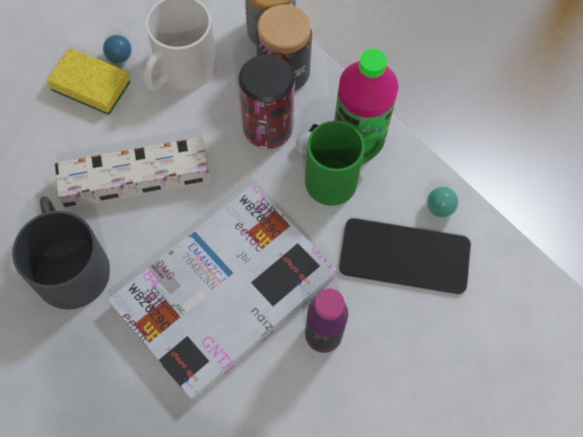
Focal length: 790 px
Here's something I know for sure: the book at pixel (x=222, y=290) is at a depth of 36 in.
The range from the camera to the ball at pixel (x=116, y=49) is 41 in.
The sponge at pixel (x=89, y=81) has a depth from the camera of 40 in.
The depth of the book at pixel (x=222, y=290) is 36 in.
